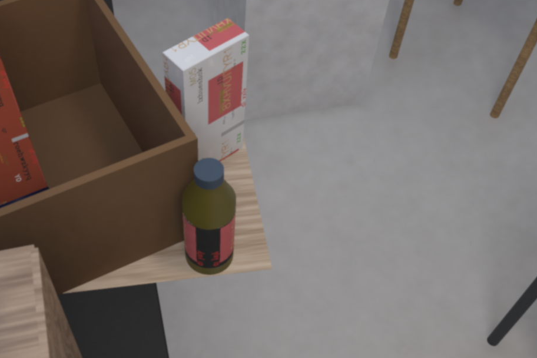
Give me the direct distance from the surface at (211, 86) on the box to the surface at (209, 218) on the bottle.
161 mm.

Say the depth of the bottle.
679 mm.

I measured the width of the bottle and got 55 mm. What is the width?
55 mm.

